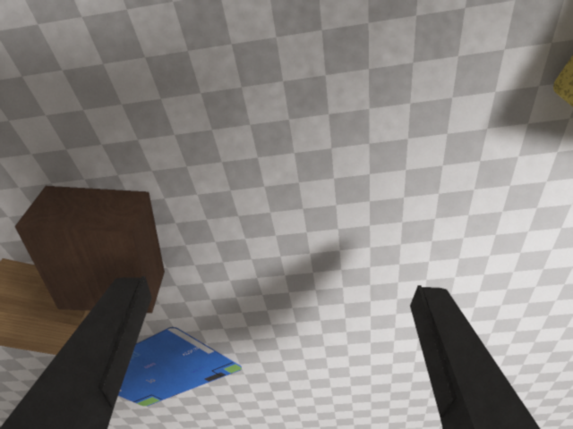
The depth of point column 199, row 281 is 17 cm.
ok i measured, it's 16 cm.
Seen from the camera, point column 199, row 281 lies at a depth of 16 cm.
